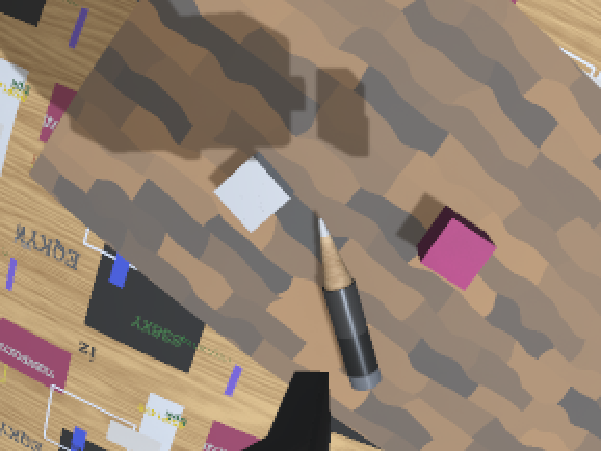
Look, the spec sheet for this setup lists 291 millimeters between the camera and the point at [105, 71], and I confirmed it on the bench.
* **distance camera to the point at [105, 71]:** 291 millimeters.
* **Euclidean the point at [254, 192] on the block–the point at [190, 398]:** 140 millimeters.
